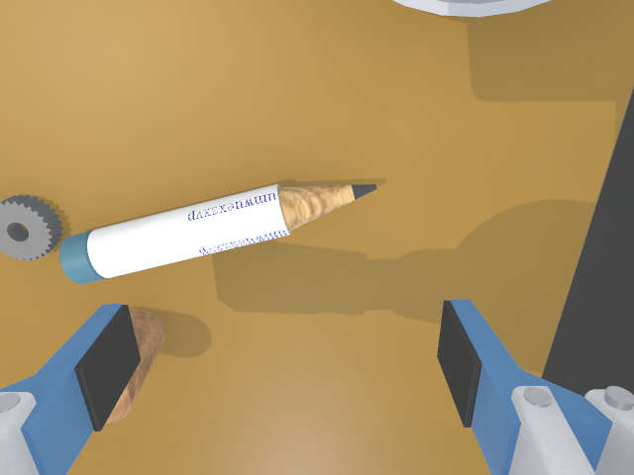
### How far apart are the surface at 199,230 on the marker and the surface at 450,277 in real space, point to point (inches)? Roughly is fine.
4 in

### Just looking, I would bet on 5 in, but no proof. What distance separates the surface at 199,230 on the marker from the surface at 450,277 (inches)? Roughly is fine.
4 in

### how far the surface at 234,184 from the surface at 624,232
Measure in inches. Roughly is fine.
43 in

